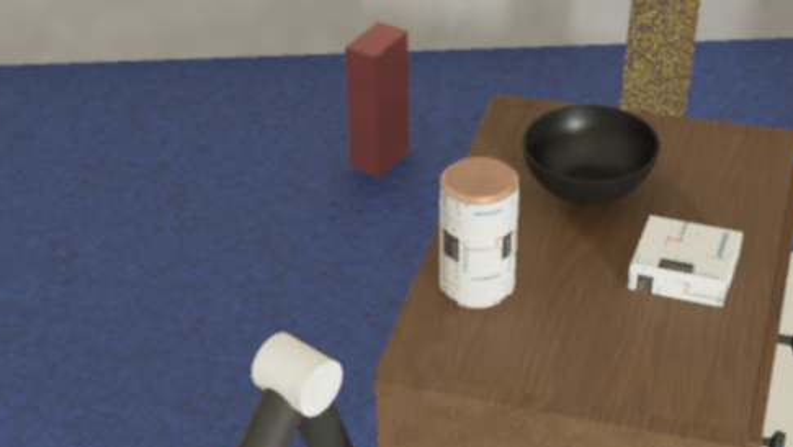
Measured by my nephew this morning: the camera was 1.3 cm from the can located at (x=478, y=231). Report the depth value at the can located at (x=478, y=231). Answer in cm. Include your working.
1.3 cm can't be right, so I'll go by the picture.
Real span ≈ 6.4 cm
Edge pixels: (440, 232), (515, 232)
Span in pixels = 515 - 440 = 75 px
Focal length ≈ 1510 px
Distance = focal length * real span / span in pixels = 1510 * 6.4 / 75 = 128.9 cm
